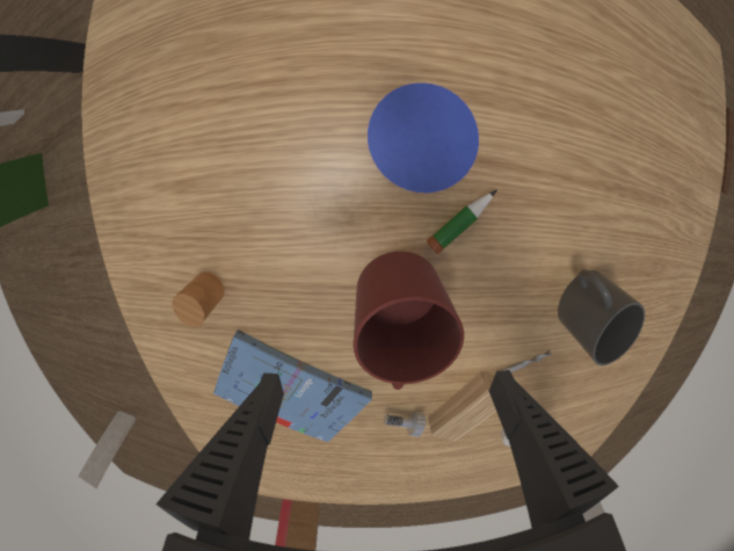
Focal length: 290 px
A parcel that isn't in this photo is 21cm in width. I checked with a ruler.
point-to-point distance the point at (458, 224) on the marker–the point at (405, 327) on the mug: 12.8cm
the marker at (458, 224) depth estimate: 25.9cm
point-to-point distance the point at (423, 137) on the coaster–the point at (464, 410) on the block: 33.7cm
